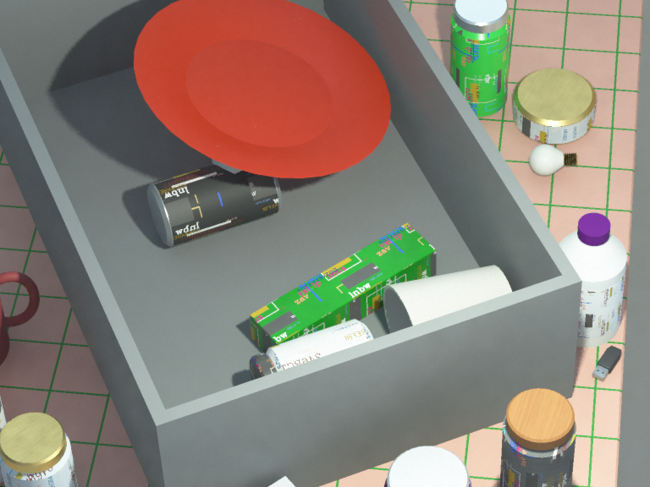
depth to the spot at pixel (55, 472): 1.98 m
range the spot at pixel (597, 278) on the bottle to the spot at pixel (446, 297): 0.14 m
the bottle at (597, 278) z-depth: 2.09 m
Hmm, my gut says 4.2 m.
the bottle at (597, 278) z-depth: 2.09 m
